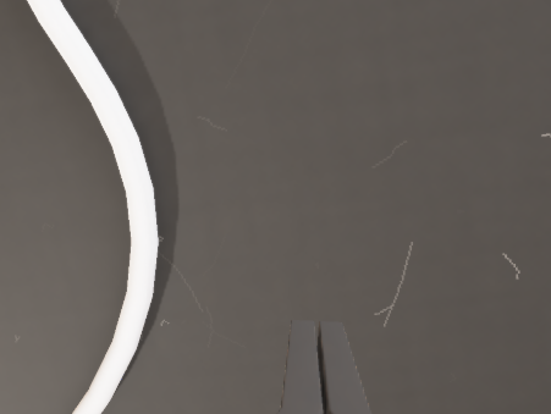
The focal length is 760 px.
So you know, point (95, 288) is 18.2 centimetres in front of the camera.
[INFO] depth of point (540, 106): 16.1 centimetres.
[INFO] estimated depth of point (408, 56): 15.8 centimetres.
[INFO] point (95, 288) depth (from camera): 18.2 centimetres.
